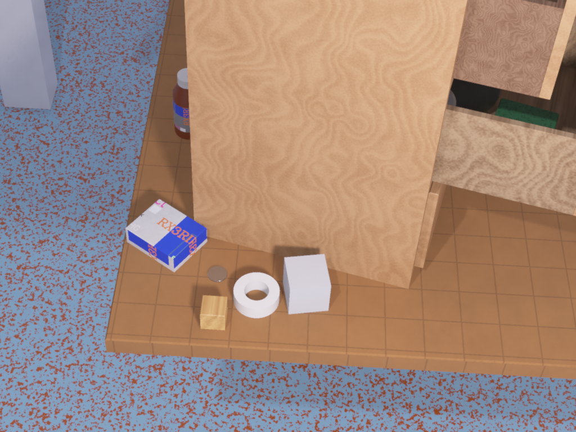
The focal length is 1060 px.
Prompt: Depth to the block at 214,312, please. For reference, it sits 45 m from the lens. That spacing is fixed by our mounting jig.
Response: That 45 m doesn't fit this picture. I'd estimate 1.32 m.

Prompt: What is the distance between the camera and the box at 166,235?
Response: 1.4 m.

